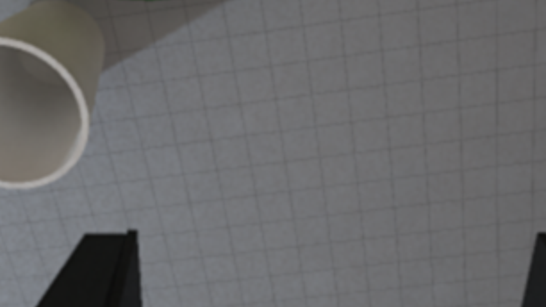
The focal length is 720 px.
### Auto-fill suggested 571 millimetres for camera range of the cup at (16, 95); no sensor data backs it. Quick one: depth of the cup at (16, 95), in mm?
372 millimetres

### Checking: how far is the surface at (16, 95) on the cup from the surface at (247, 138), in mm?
130 millimetres

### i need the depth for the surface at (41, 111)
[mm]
372 millimetres

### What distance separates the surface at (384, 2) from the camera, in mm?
379 millimetres

